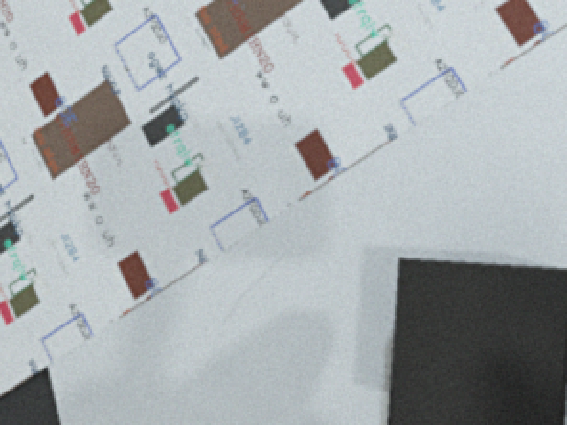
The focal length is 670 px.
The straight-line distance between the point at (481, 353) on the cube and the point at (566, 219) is 0.061 m.
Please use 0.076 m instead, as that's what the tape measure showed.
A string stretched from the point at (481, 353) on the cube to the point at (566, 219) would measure 0.076 m.
